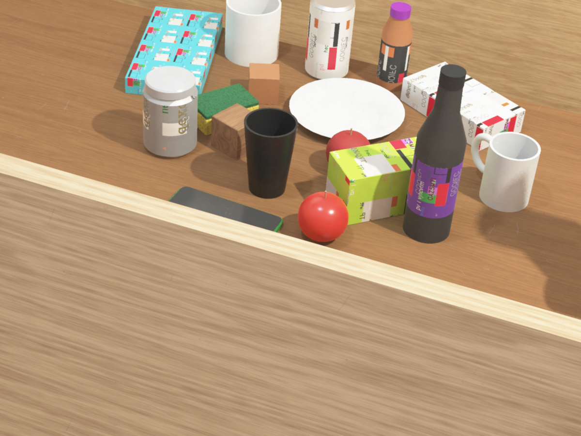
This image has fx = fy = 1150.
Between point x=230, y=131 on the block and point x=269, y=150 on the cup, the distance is 119 mm.
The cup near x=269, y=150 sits 1433 mm from the camera.
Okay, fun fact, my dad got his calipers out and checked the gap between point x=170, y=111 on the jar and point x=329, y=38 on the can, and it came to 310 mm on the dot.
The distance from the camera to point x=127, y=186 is 1491 mm.
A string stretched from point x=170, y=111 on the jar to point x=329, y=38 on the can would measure 310 mm.
